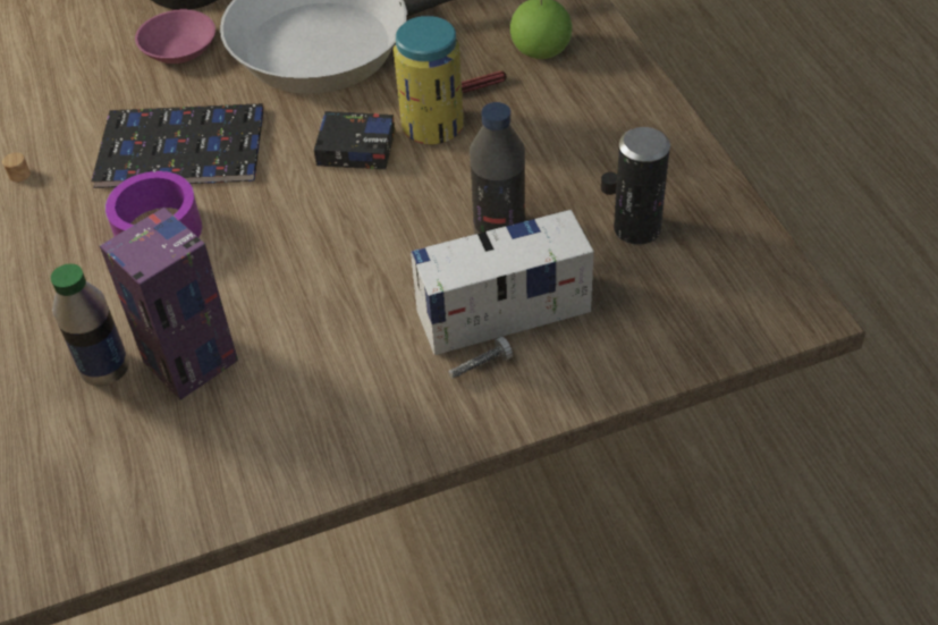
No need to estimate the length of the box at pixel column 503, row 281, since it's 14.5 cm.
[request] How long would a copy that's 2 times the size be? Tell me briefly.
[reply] It works out to 29 cm.
